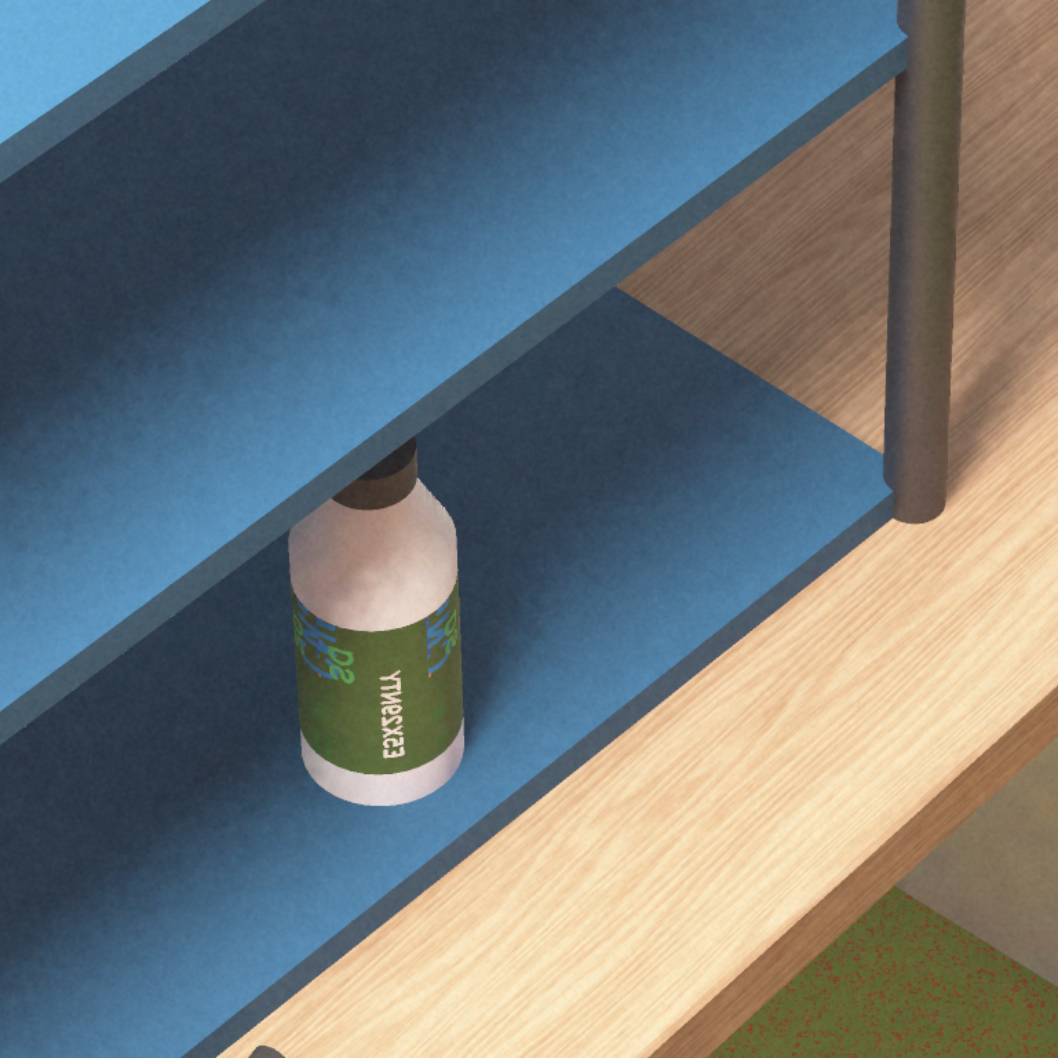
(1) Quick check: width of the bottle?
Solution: The bottle: about 5 cm.
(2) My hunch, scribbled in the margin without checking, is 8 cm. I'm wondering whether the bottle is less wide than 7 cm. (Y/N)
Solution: Y.
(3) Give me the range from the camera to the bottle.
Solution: About 198 cm from the camera.
